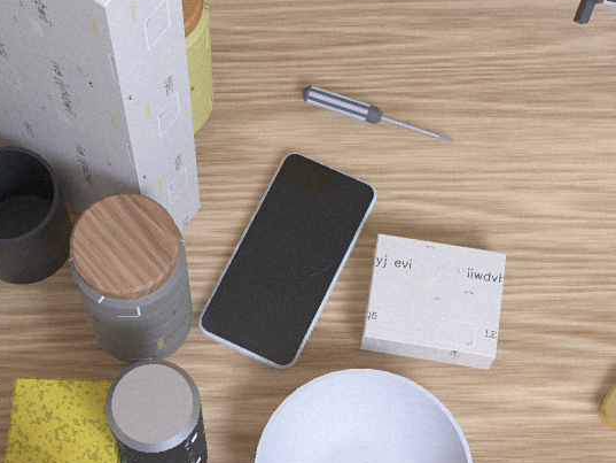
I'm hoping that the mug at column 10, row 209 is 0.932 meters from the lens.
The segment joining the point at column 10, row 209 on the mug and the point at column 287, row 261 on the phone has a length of 0.195 meters.
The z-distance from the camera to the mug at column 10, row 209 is 0.904 meters.
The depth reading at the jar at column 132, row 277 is 0.742 meters.
